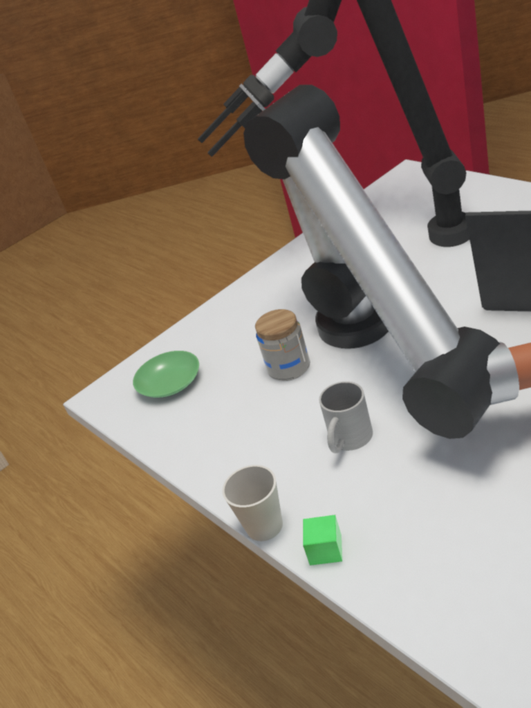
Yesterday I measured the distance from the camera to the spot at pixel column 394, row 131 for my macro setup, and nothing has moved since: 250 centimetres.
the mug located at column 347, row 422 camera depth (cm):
125.9
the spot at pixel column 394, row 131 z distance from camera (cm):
250
